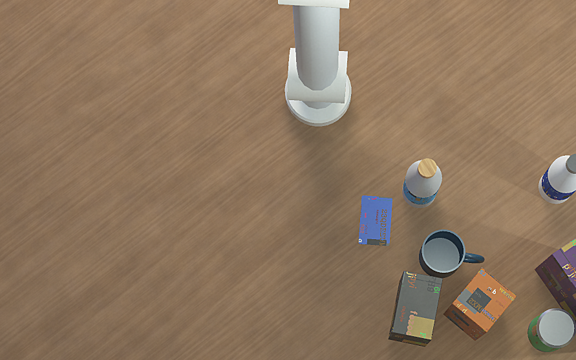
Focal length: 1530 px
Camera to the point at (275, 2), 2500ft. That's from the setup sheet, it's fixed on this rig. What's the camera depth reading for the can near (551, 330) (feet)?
8.2ft
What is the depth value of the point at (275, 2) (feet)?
Roughly 9ft. The 2500ft figure must have the wrong number or unit.
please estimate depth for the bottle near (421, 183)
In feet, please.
8.2ft
